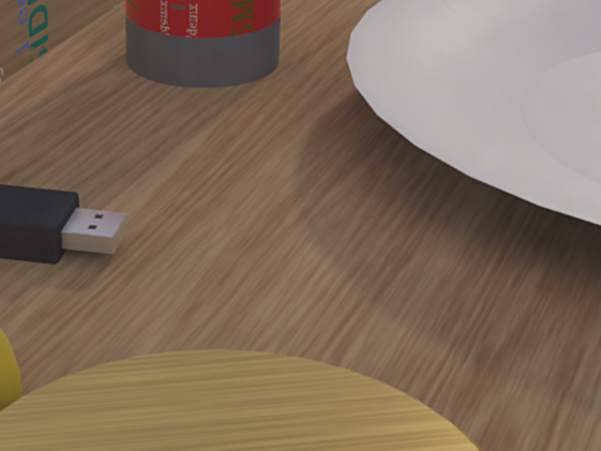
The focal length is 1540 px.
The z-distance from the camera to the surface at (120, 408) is 23 cm.
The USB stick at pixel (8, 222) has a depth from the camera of 33 cm.
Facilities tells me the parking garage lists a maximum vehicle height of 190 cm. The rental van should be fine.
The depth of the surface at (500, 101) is 41 cm.
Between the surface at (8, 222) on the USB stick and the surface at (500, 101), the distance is 15 cm.
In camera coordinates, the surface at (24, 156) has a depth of 39 cm.
